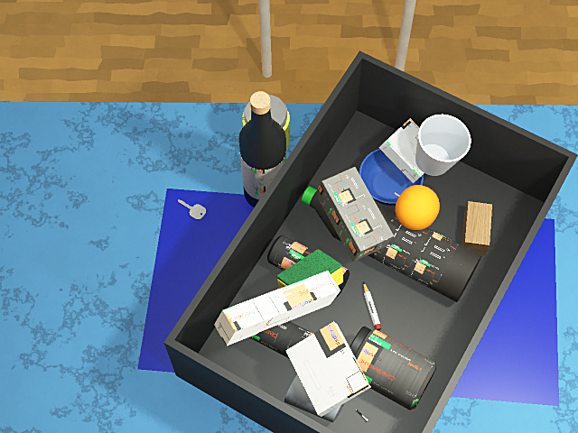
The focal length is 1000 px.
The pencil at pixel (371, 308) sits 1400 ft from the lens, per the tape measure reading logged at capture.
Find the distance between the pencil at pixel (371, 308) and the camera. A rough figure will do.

That 1400 ft doesn't fit this picture. I'd estimate 5 ft.

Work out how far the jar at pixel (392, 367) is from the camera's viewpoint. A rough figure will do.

approx. 5 ft

